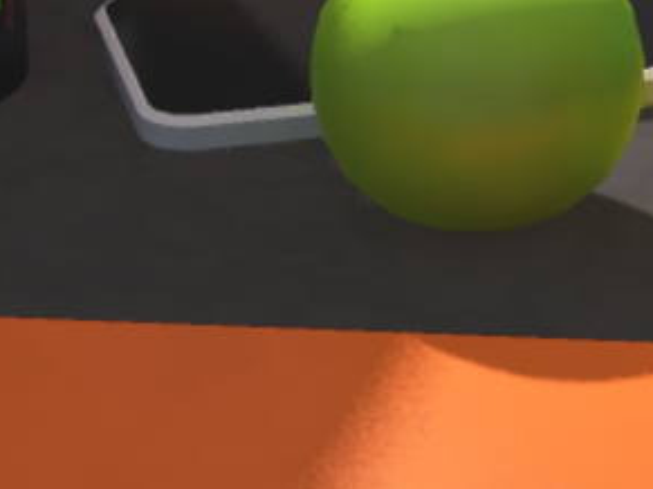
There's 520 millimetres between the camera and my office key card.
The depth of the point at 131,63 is 591 millimetres.
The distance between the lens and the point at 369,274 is 518 millimetres.
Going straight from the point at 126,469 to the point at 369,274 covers 79 millimetres.
